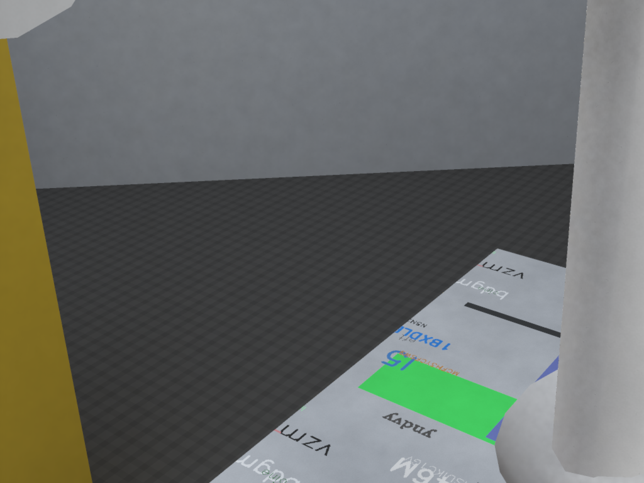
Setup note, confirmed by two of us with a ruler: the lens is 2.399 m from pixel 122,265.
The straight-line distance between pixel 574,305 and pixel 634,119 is 0.076 m.
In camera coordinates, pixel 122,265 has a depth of 2.399 m.
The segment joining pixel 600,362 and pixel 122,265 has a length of 2.188 m.
